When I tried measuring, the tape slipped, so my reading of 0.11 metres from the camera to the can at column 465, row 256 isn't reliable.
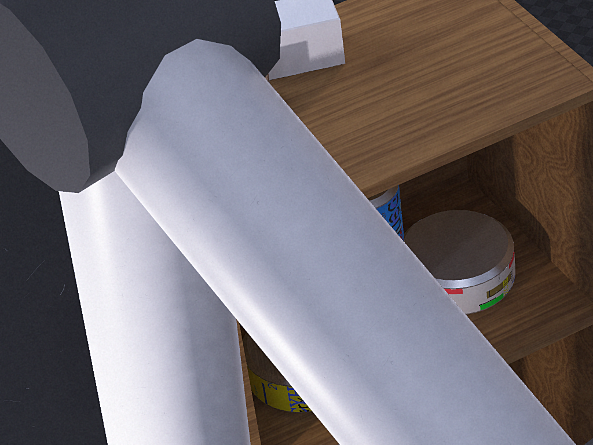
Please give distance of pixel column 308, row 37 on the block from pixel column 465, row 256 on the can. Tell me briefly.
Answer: That's roughly 0.22 metres.
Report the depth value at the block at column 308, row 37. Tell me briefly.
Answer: It's roughly 1.31 metres from the lens.
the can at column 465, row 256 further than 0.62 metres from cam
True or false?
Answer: true
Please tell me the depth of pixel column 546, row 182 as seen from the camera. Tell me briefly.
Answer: The depth is 1.41 metres.
